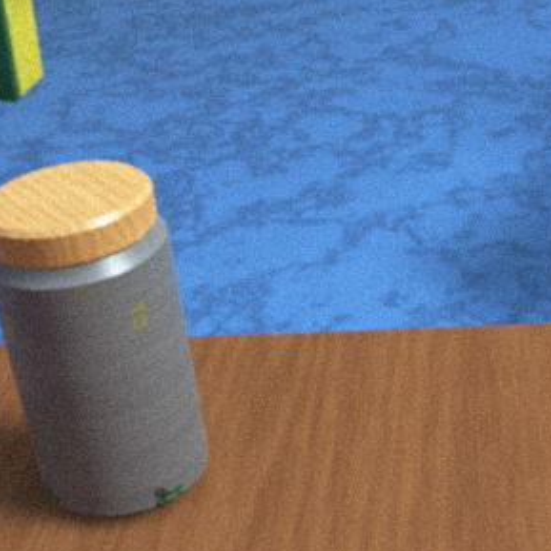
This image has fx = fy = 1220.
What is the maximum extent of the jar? 0.134 m
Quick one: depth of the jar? 0.428 m
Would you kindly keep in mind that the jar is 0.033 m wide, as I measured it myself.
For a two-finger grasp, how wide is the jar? 0.033 m
